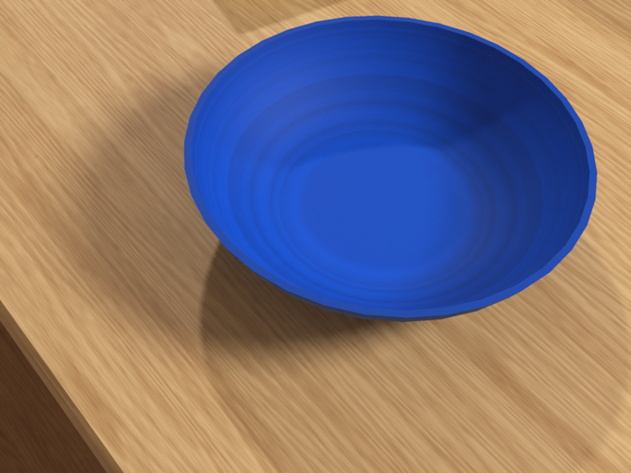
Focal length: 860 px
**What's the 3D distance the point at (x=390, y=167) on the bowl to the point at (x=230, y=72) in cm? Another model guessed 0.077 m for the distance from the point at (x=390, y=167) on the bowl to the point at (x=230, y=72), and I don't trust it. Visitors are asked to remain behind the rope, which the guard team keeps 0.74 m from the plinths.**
It's about 8.4 cm.

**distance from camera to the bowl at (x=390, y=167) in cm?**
It's roughly 39.1 cm from the lens.

